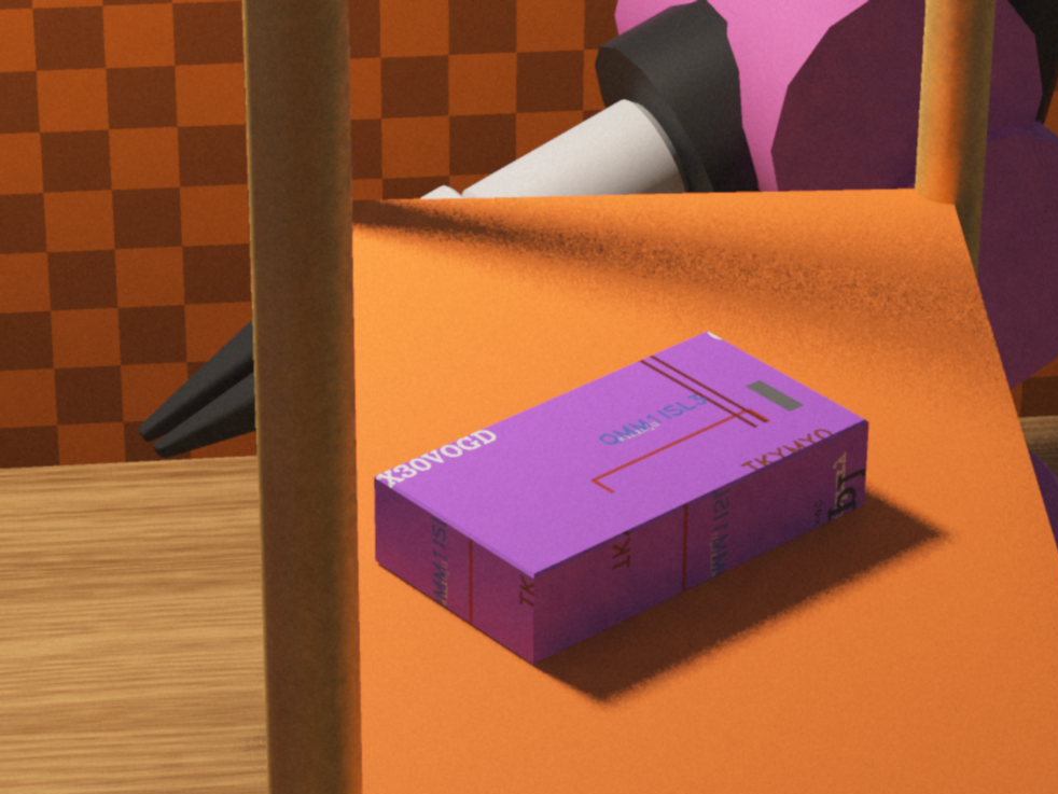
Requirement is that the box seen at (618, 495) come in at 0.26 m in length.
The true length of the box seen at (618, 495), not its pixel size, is 0.12 m.
